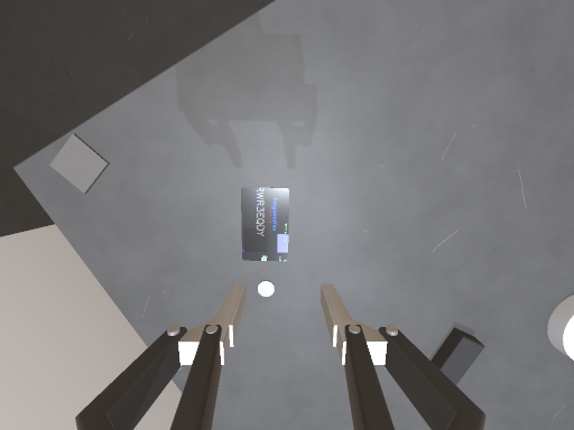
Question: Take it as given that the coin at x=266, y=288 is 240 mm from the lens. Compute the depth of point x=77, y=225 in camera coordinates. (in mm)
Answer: Approx. 231 mm.

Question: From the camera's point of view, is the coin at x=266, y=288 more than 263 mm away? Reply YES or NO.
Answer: NO.

